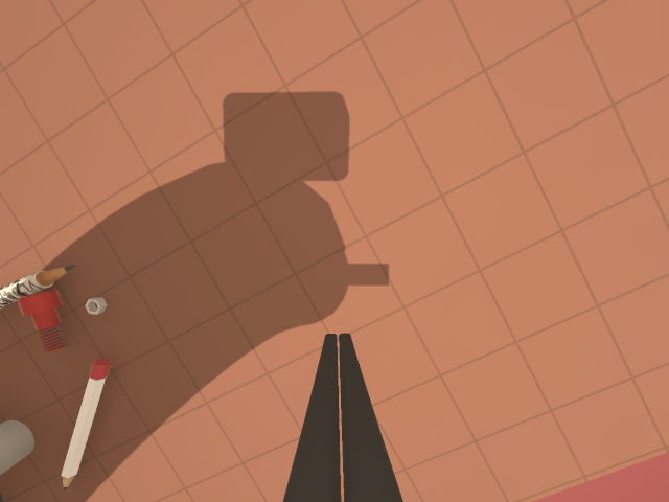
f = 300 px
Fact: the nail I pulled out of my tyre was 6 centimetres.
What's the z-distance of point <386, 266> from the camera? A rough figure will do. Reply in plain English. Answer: The distance between the lens and point <386, 266> is 18 centimetres.
